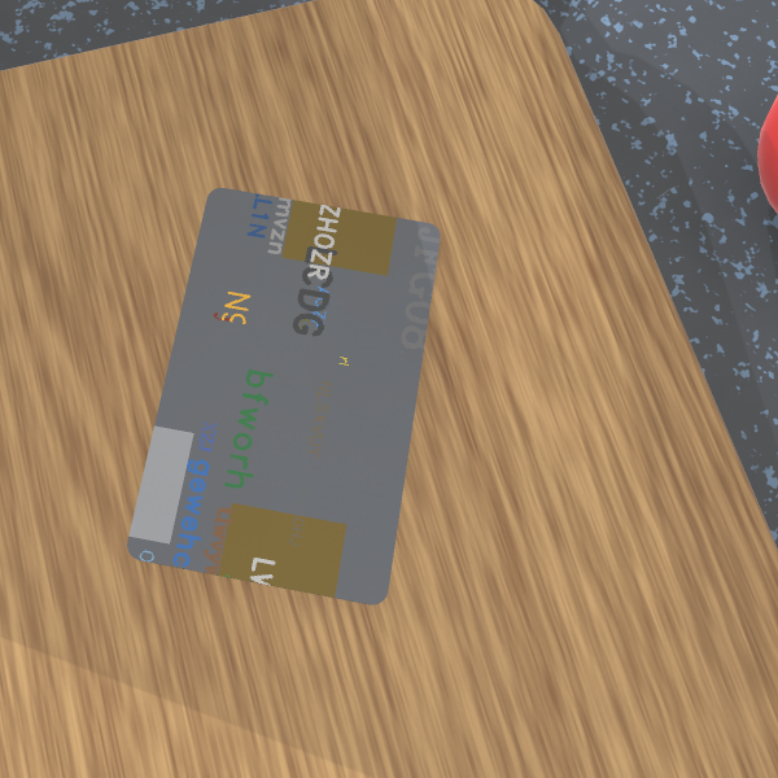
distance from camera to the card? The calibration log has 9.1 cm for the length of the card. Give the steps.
Physical span = 9.1 cm (given)
Opposite edges: (254, 581), (326, 205)
Span in pixels = √((326 - 254)² + (581 - 205)²) = 383 px
Focal length ≈ 880 px
Depth = focal length · physical span / span in pixels = 880 · 9.1 / 383 = 20.9 cm
